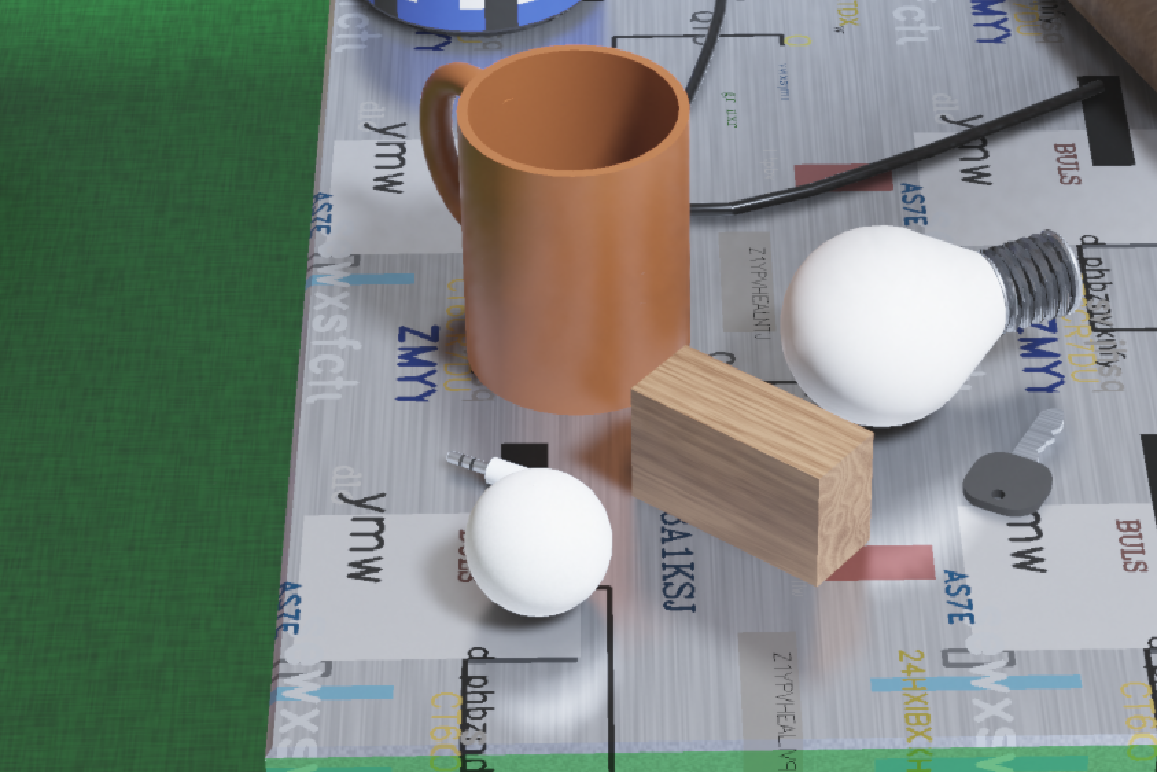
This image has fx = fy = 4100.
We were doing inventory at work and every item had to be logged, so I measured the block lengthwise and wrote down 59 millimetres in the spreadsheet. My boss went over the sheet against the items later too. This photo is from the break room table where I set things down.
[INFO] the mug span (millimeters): 86
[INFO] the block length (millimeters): 59
